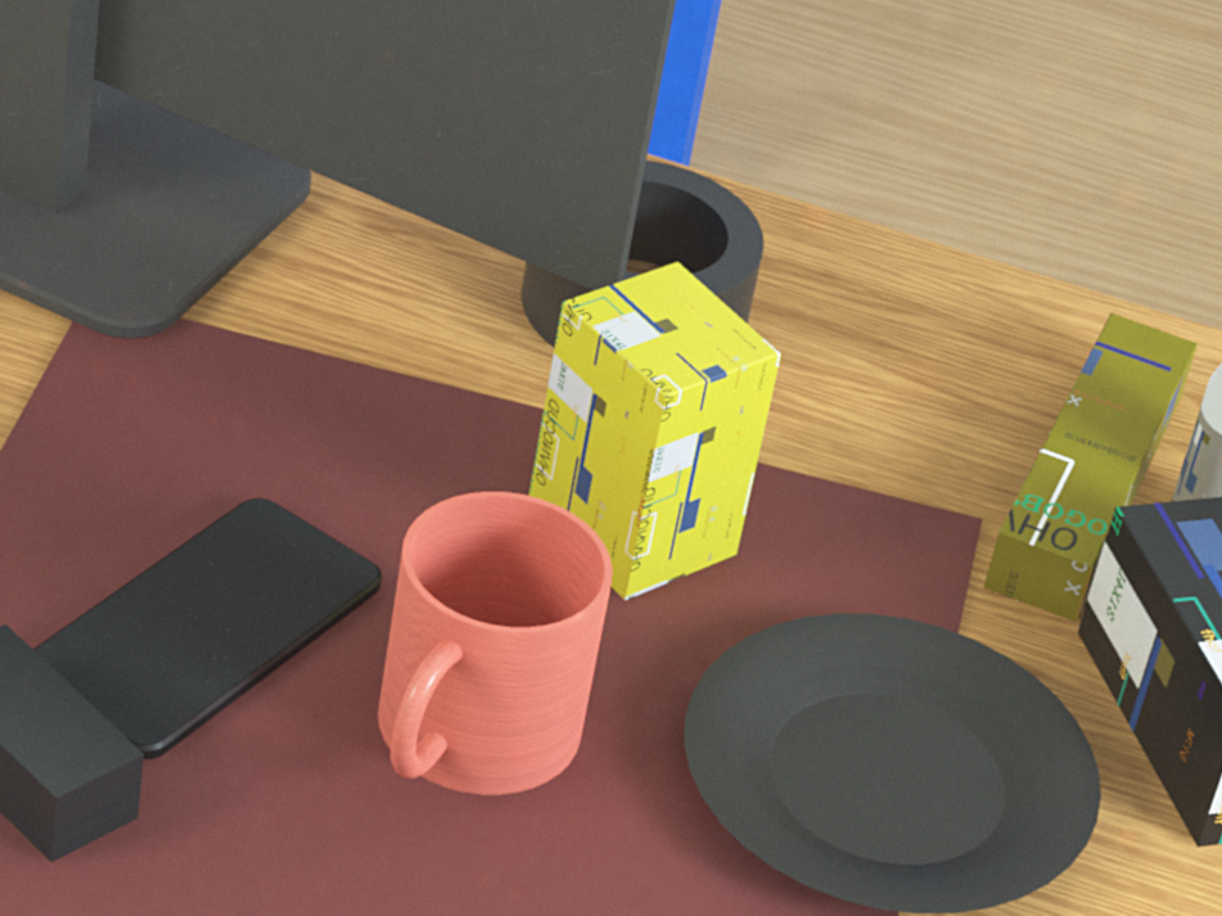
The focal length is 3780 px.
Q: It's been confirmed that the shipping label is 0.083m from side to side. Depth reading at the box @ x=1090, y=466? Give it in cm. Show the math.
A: Actual size ~ 4.8 cm
Edges: (1044, 444), (1138, 488)
Size in pixels = sqrt((1138 - 1044)**2 + (488 - 444)**2) = 104 px
Depth = focal length * actual size / size in pixels = 3780 * 4.8 / 104 = 174.5 cm
